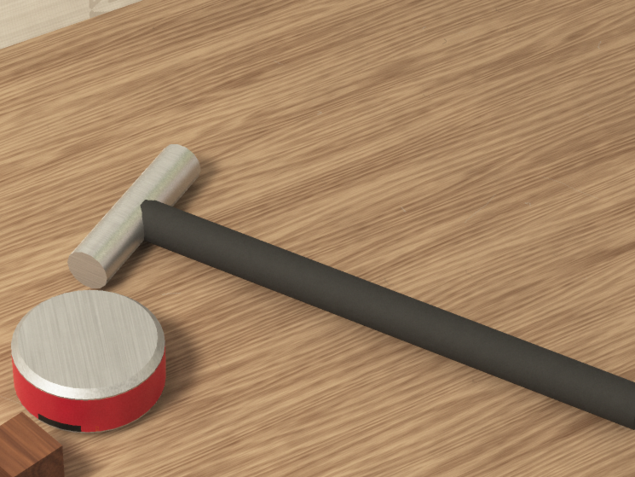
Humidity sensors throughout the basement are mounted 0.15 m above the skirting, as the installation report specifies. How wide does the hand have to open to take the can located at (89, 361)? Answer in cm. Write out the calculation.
Distance ≈ 130.5 cm
Opposite edges: (12, 364), (165, 359)
Size in pixels = √((165 - 12)² + (364 - 359)²) = 153 px
Focal length ≈ 2380 px
True size = distance · size in pixels / focal length = 130.5 · 153 / 2380 = 8.4 cm
